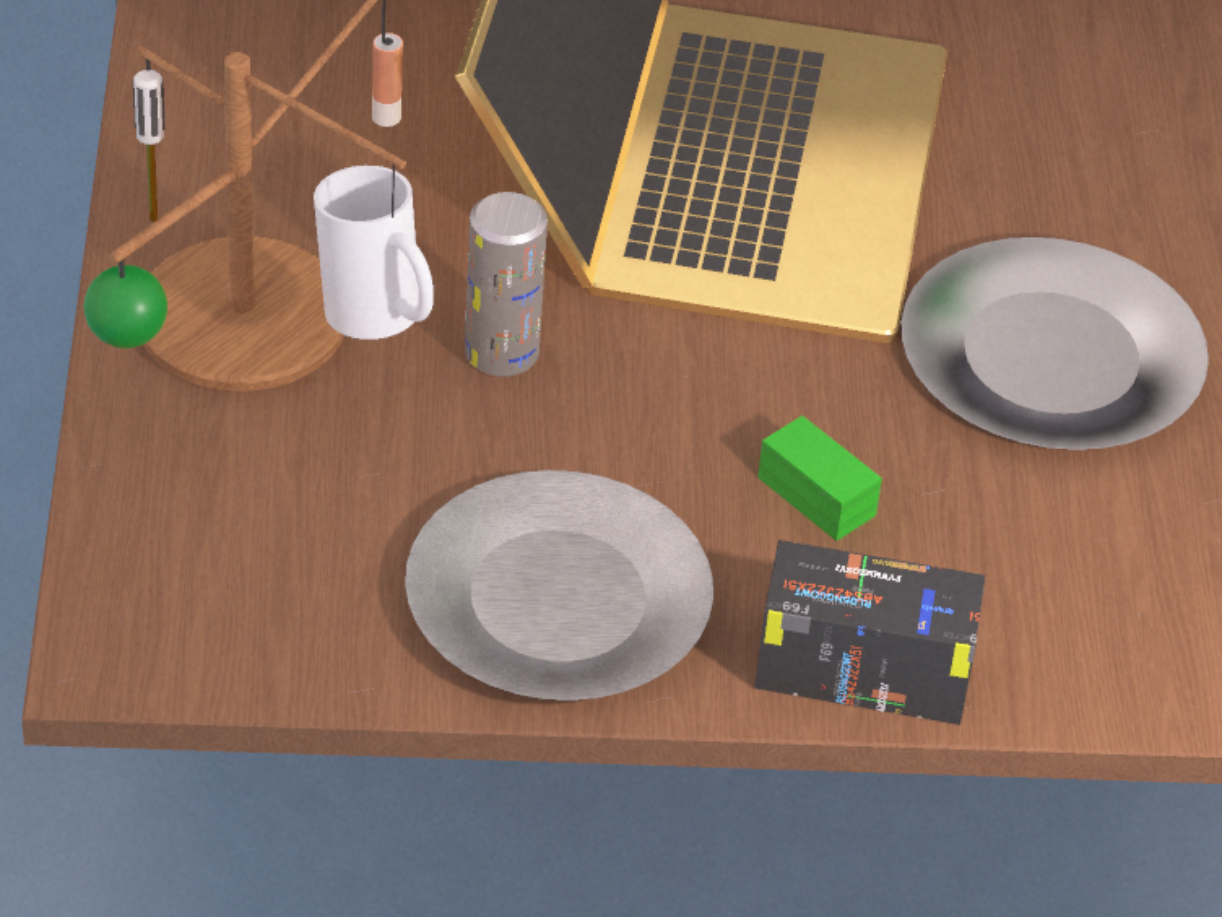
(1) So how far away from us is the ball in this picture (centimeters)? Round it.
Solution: 239
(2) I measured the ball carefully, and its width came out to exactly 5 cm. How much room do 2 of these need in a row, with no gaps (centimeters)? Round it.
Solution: 10
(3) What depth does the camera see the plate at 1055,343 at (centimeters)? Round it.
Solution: 232
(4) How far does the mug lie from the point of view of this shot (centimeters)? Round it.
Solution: 217
